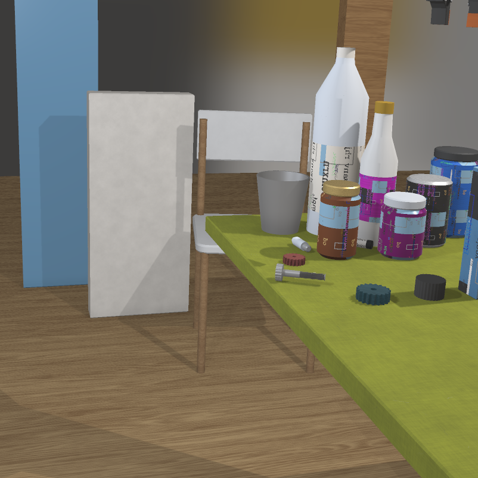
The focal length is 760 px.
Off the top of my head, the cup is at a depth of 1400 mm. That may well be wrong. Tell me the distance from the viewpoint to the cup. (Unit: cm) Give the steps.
True size ~ 7.5 cm
Opposite edges: (259, 202), (304, 202)
Apparent size = 304 - 259 = 45 px
Distance from the camera = focal length * true size / apparent size = 760 * 7.5 / 45 = 126.7 cm
